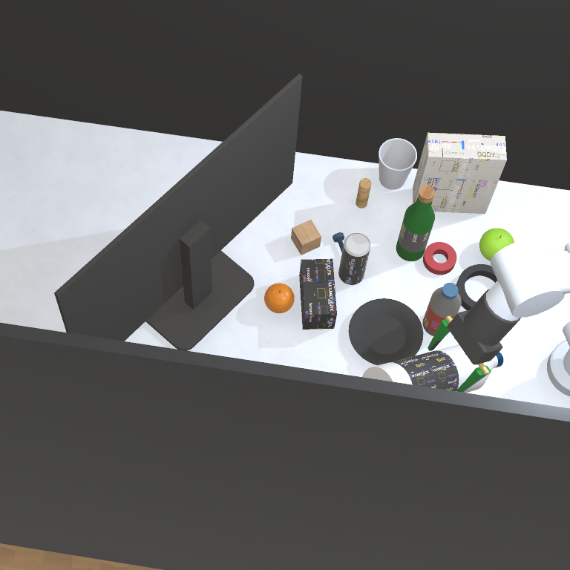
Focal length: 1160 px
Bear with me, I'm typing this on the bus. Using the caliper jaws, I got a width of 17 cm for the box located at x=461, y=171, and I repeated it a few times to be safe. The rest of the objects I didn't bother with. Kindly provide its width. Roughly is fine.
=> 17 cm
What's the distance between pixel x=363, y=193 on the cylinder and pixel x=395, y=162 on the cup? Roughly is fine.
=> 14 cm
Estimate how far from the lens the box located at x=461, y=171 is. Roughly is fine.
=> 238 cm
